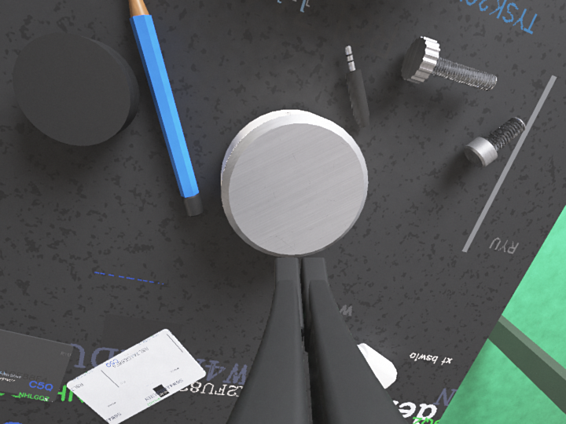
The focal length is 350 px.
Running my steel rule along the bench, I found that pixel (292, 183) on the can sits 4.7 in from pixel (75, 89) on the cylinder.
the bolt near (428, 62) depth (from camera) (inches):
7.8
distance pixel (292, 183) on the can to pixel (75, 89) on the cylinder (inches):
4.7
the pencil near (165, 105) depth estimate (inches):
7.7
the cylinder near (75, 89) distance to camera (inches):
6.9
